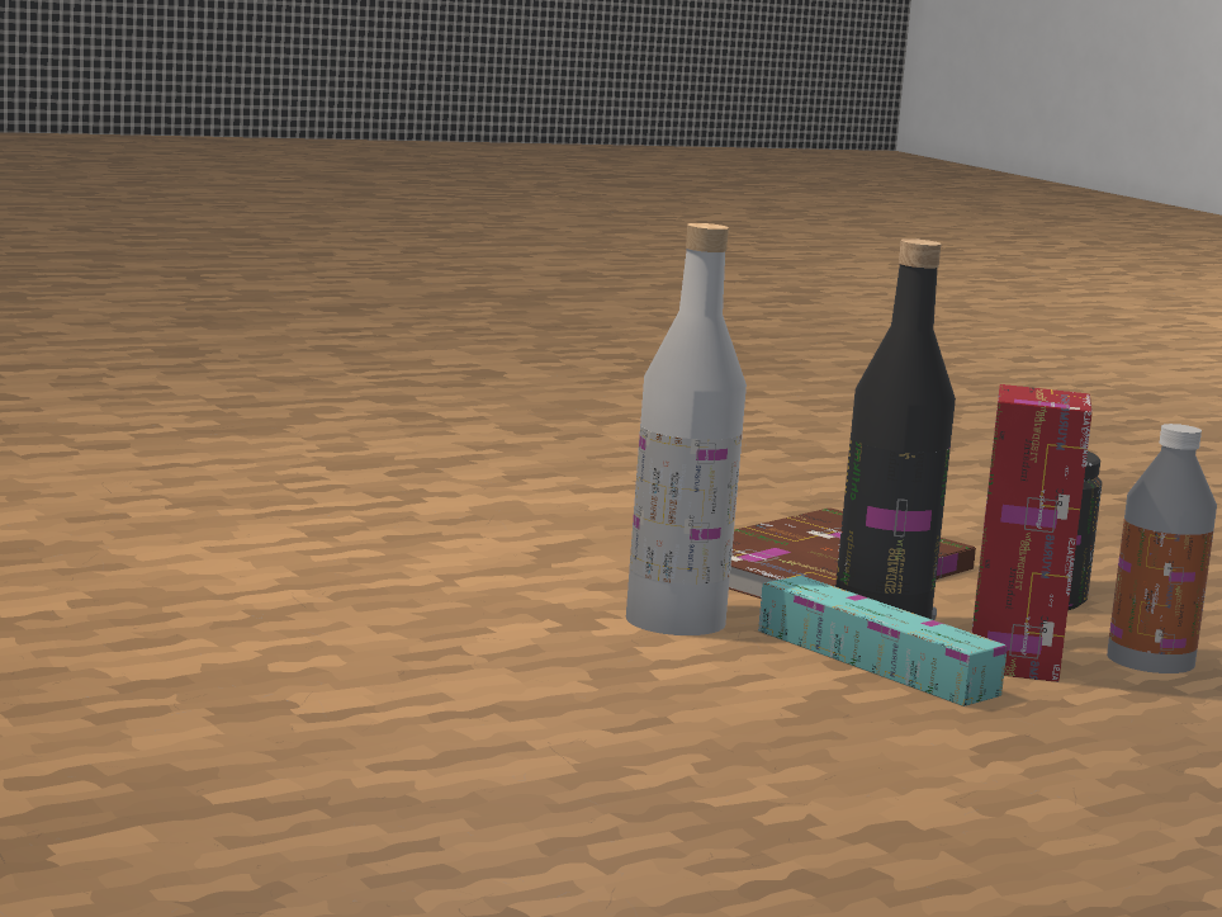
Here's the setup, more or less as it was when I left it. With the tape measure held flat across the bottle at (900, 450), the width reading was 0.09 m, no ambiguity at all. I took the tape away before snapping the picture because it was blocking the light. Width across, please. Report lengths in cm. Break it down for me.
Real size = 9.0 cm (from the question)
There's nothing to calculate: the width is 9.0 cm.
